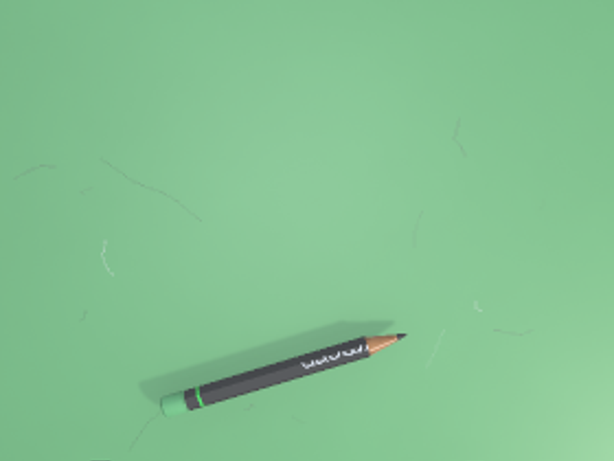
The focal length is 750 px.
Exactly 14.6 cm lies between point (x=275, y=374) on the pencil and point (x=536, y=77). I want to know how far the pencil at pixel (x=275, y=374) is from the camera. 28.1 cm from the camera.
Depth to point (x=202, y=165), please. 27.7 cm.
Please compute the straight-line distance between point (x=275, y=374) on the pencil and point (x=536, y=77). 14.6 cm
